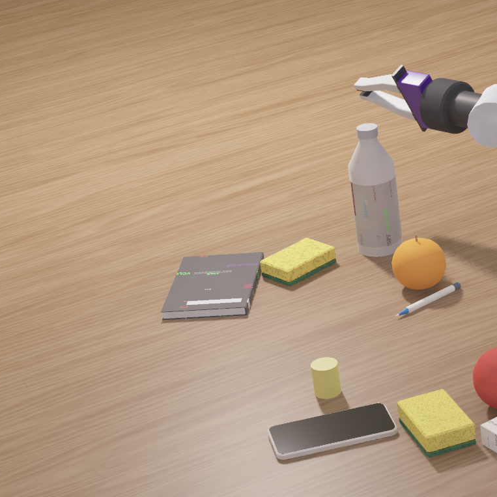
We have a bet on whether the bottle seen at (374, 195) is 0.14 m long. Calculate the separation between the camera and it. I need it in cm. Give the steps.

Physical size ≈ 19.6 cm
Edges: (366, 123), (381, 256)
Size in the image = √((381 − 366)² + (256 − 123)²) = 134 px
Focal length ≈ 1630 px
Depth = focal length × physical size / size in the image = 1630 × 19.6 / 134 = 238.4 cm
